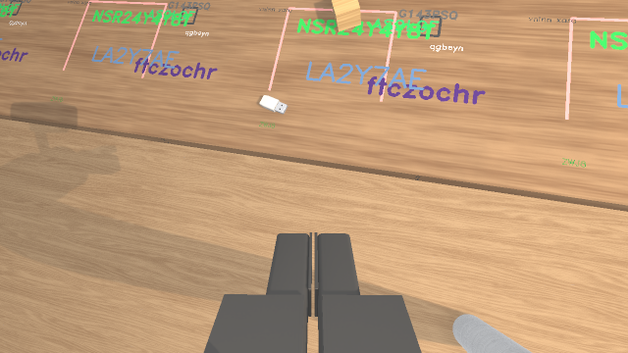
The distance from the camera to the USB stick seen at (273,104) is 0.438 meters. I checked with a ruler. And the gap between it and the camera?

0.438 meters

